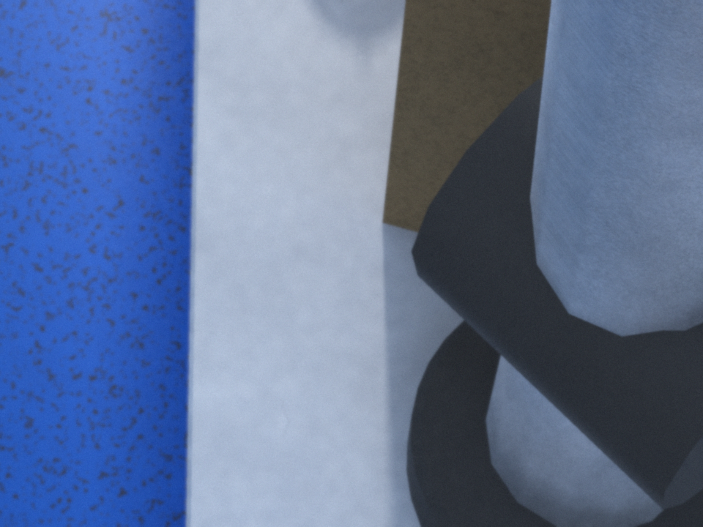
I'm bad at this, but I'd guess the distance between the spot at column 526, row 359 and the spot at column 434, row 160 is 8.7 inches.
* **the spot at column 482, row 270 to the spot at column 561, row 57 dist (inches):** 5.5
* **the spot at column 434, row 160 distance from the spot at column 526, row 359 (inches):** 7.1
